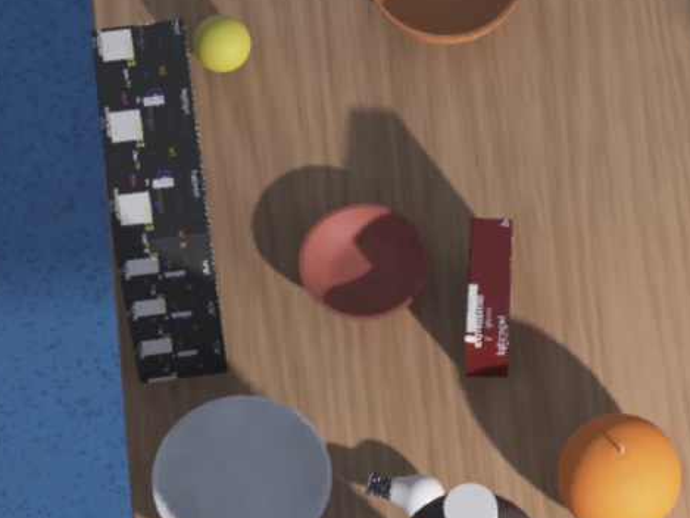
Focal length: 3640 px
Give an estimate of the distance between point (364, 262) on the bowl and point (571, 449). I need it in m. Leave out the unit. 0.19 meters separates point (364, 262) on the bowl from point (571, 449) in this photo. 0.19
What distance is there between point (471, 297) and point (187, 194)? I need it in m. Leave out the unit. 0.2
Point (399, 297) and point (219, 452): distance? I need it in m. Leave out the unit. 0.14
